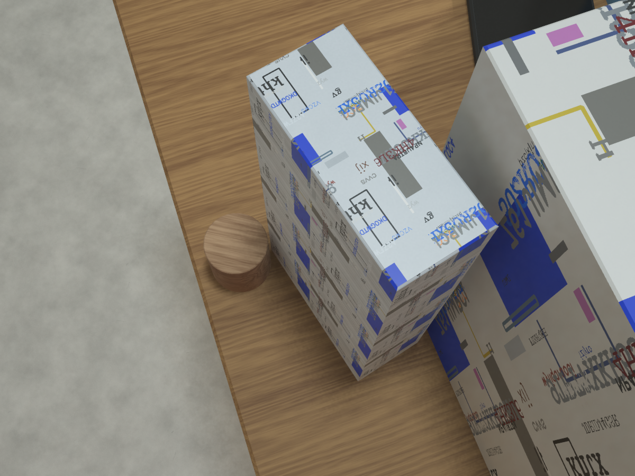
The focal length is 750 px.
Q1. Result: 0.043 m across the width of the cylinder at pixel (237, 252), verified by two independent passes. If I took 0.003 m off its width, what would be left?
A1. That would be 0.04 m.

